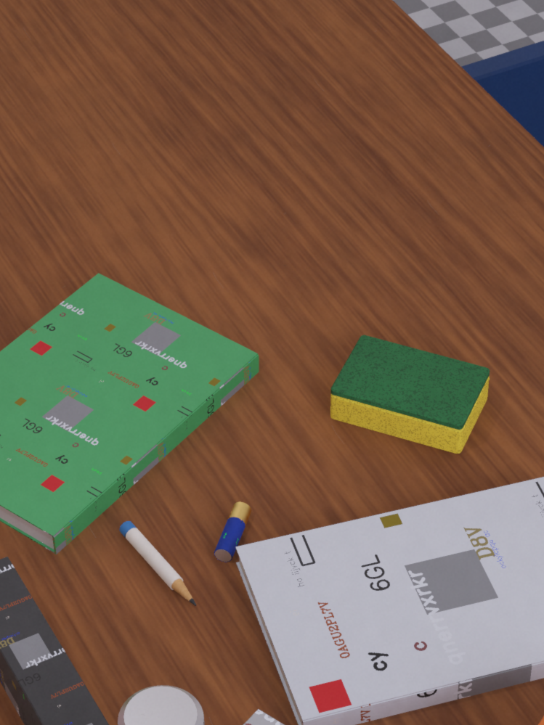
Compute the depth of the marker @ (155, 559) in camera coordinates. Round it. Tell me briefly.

Roughly 1.5 metres.

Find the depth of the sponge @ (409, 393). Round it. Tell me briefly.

Approximately 1.6 metres.

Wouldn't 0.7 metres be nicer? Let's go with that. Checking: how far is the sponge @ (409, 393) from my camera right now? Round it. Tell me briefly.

Estimated at 1.6 metres.

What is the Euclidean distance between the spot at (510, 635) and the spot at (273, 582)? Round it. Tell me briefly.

0.2 metres or so.

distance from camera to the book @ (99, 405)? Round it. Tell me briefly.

Roughly 1.6 metres from the viewpoint.

